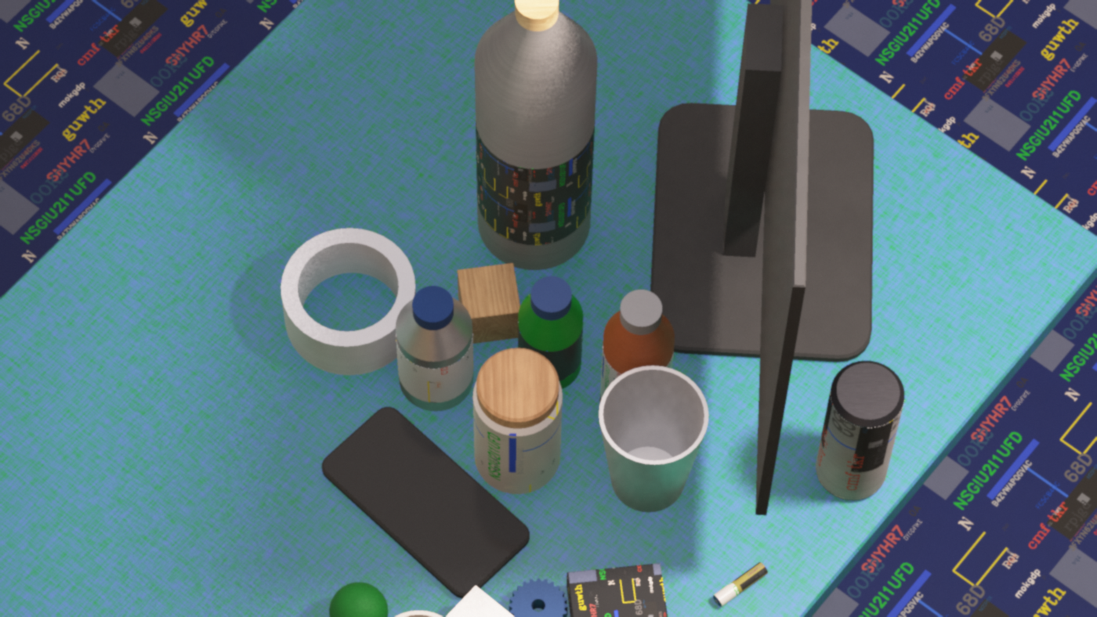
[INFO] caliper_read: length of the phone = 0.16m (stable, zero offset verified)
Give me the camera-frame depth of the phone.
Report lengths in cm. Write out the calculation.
True size = 16.0 cm, as given
Edges: (352, 434), (500, 569)
Size in pixels = √((500 - 352)² + (569 - 434)²) = 200 px
Focal length ≈ 3230 px
Depth = focal length × true size / size in pixels = 3230 × 16.0 / 200 = 258.4 cm
